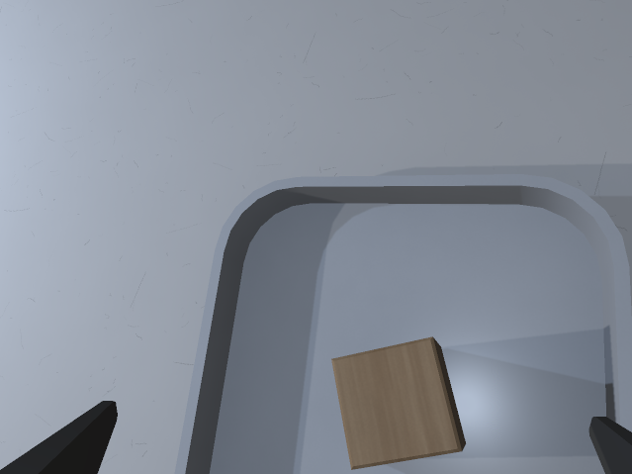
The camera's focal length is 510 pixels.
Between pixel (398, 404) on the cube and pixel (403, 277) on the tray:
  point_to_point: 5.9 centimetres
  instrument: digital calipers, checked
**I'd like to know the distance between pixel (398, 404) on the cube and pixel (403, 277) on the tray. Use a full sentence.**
A straight line from pixel (398, 404) on the cube to pixel (403, 277) on the tray would be 5.9 centimetres long.

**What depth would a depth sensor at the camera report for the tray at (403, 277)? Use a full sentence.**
The distance between the lens and the tray at (403, 277) is 20.5 centimetres.

